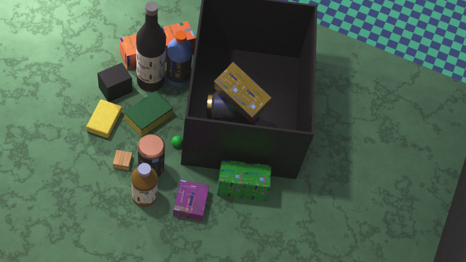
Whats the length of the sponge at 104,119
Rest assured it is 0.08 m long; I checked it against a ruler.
0.08 m

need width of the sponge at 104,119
0.05 m

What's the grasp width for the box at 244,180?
0.1 m

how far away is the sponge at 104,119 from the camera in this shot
1.47 m

